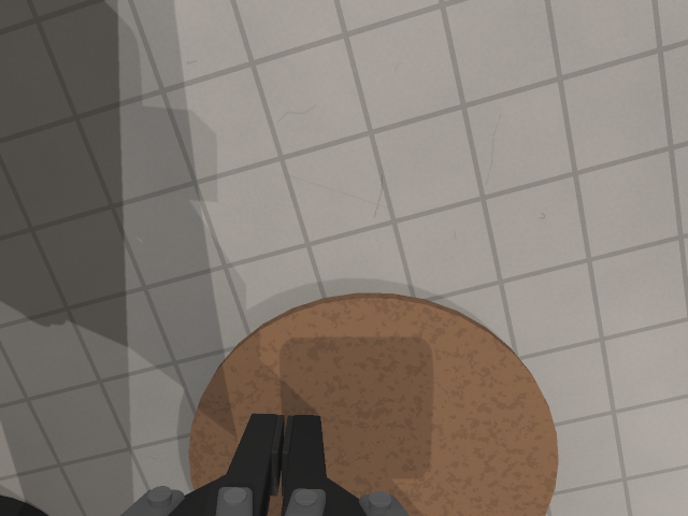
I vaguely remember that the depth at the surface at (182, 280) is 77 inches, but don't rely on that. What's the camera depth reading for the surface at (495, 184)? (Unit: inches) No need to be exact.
The camera is 5 inches from the surface at (495, 184).

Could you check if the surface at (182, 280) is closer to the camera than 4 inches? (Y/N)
N

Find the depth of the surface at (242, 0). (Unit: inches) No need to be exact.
That's 5 inches.

